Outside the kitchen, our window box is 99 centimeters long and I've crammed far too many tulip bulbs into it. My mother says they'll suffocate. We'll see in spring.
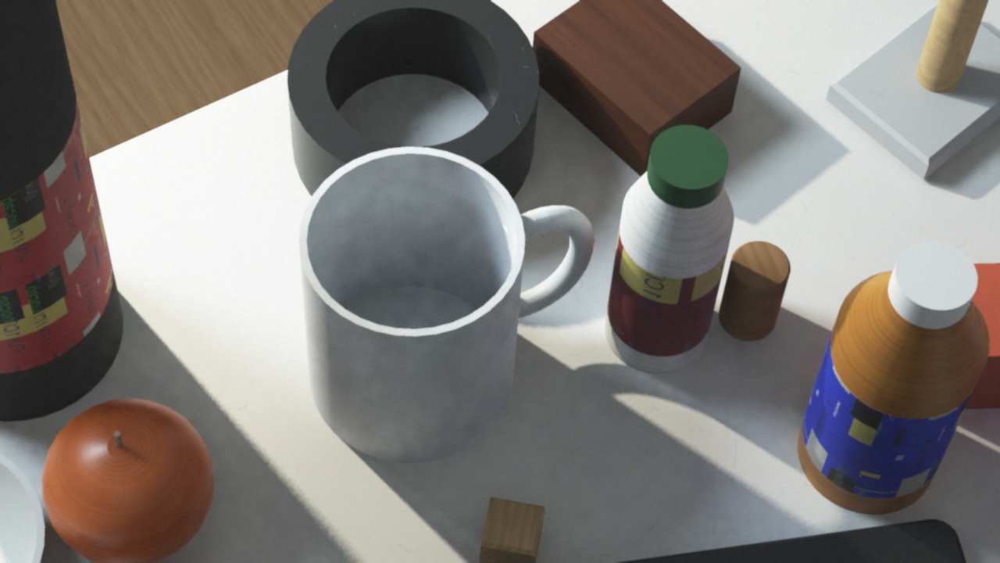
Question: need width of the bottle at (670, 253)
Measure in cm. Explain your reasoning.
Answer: Depth ~ 84.8 cm
Edge pixels: (617, 240), (725, 258)
Apparent size = sqrt((725 - 617)**2 + (258 - 240)**2) = 109 px
Focal length ~ 2140 px
Real size = depth * apparent size / focal length = 84.8 * 109 / 2140 = 4.3 cm
